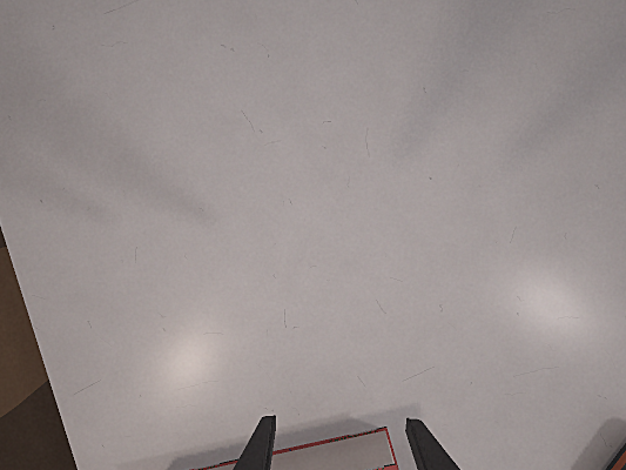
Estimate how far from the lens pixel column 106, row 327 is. around 20 centimetres
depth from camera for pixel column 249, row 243 around 18.6 centimetres
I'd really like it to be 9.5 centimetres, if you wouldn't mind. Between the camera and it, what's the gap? around 18.6 centimetres
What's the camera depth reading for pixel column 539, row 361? around 20.1 centimetres
